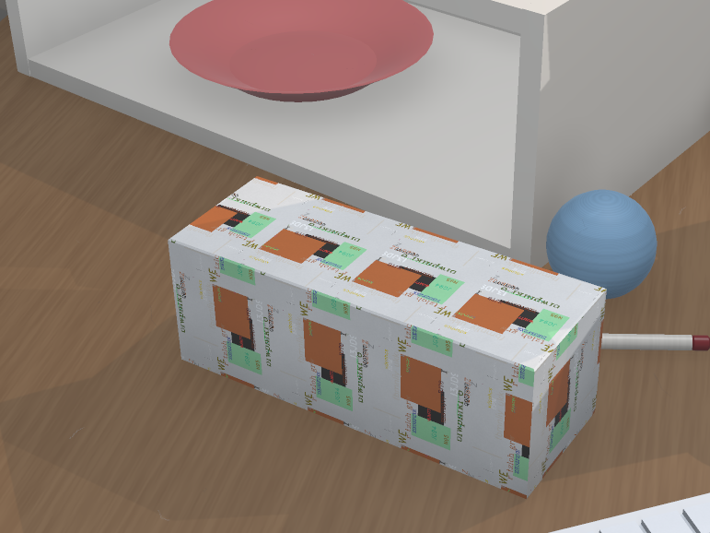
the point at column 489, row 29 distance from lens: 986 millimeters.
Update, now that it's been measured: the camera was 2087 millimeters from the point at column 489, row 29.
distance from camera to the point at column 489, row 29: 2087 millimeters.
